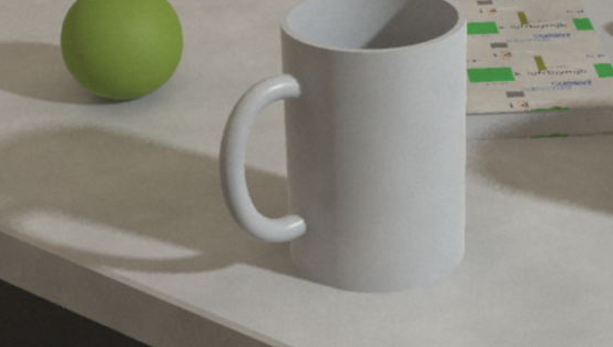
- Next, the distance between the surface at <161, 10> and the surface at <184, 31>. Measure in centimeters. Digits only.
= 10.7
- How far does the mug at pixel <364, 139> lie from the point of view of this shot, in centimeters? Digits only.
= 62.1
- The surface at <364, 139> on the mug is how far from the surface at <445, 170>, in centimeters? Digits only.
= 4
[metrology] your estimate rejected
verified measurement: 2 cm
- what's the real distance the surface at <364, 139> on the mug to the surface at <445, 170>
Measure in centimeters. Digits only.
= 2
